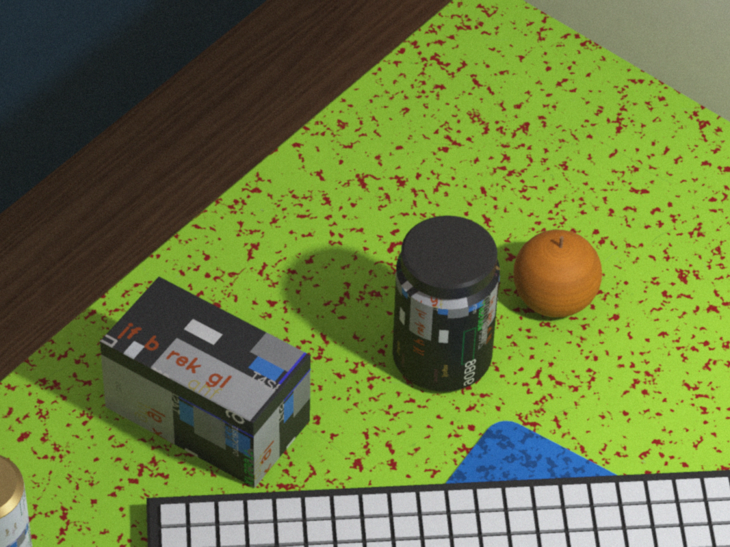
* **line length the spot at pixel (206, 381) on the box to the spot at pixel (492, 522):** 0.21 m
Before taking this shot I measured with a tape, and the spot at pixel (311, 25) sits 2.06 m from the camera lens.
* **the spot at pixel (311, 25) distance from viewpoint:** 2.06 m
